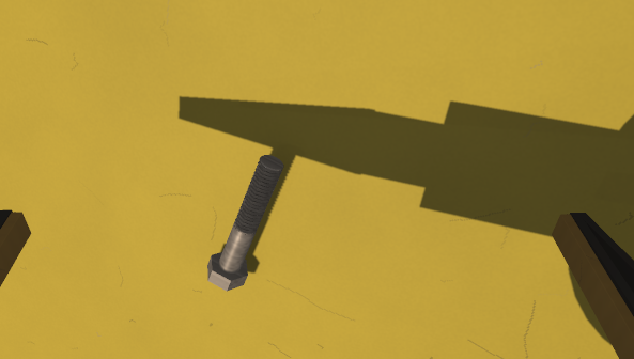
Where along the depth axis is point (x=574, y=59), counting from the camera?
The camera is 9.2 cm from point (x=574, y=59).

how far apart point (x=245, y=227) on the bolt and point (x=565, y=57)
About 7.7 cm apart.

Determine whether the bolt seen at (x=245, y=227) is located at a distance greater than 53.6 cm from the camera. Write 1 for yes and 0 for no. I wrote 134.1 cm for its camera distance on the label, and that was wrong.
0.

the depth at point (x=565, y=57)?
Somewhere near 9.3 cm.

